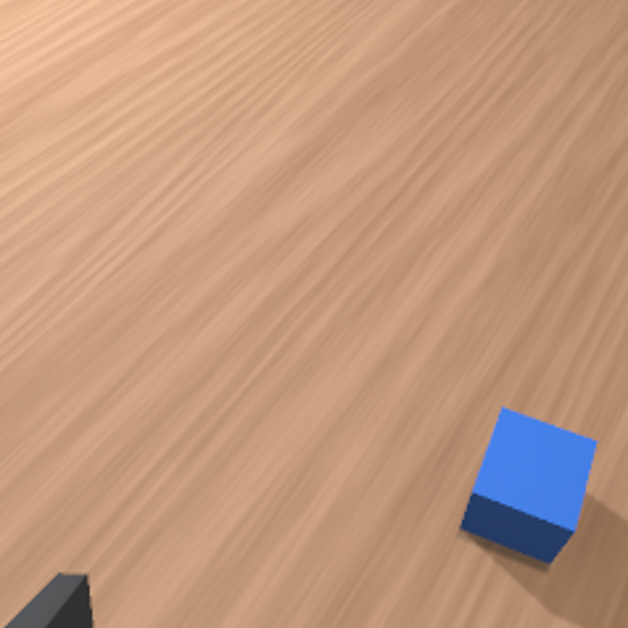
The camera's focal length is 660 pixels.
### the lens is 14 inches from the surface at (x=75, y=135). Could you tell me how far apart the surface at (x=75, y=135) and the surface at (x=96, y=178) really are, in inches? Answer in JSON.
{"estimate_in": 1.4}

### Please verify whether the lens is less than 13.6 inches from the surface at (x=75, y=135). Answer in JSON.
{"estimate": false}

